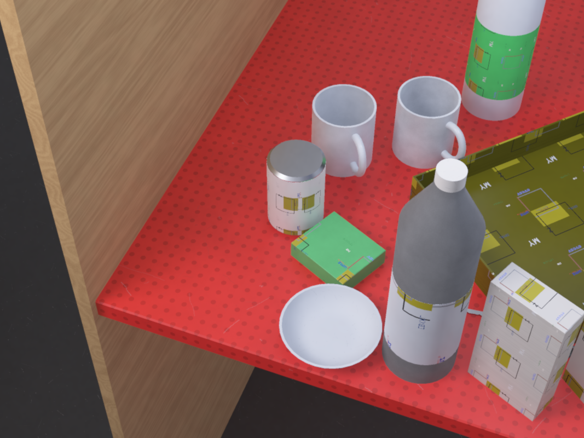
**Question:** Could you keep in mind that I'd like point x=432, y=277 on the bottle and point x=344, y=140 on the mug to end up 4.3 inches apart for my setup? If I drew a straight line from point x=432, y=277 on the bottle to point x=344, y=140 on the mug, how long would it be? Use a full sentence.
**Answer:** Measured in 3D, the distance from point x=432, y=277 on the bottle to point x=344, y=140 on the mug is 14.2 inches.

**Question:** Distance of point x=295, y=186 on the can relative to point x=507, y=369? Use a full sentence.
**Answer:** Measured point to point, point x=295, y=186 on the can and point x=507, y=369 are 13.2 inches apart.

